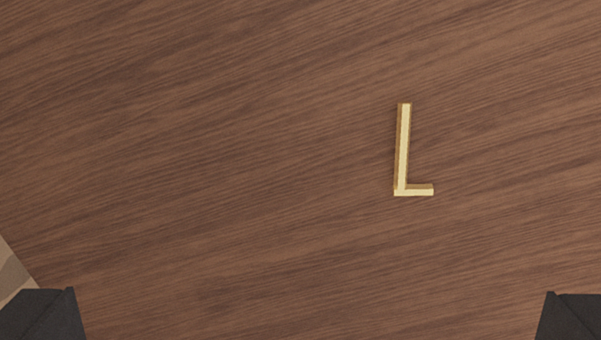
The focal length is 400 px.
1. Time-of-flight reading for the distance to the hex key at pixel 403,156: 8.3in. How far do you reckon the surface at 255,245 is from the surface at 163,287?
~2.8in
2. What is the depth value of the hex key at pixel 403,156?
8.3in
